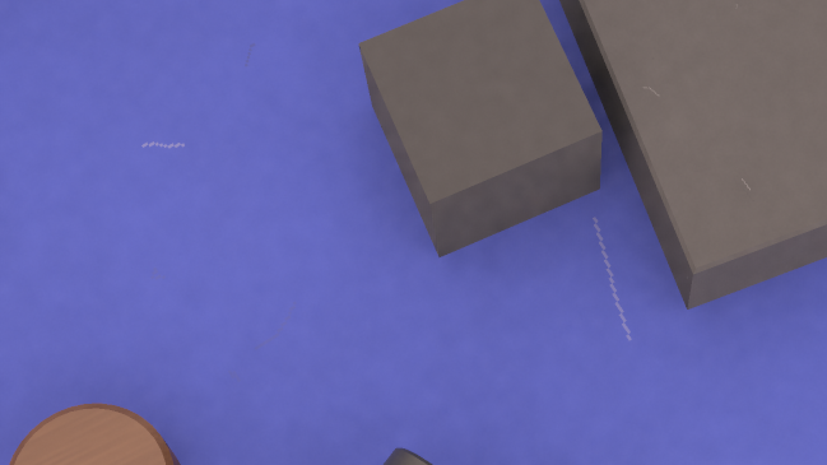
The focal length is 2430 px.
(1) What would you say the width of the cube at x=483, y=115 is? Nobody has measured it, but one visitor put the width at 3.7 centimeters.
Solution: 4 centimeters.
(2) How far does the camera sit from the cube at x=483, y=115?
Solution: 47.6 centimeters.
